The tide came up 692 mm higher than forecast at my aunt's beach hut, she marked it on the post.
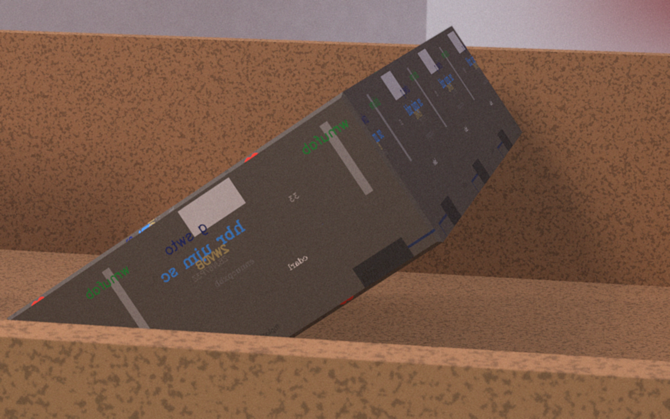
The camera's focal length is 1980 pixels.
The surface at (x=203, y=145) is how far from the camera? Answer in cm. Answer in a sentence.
The depth is 63.7 centimetres.
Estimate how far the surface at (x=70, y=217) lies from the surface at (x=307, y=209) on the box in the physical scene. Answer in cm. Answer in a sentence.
I get 25.2 centimetres.
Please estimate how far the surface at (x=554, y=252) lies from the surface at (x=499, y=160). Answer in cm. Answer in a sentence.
That's roughly 11.1 centimetres.
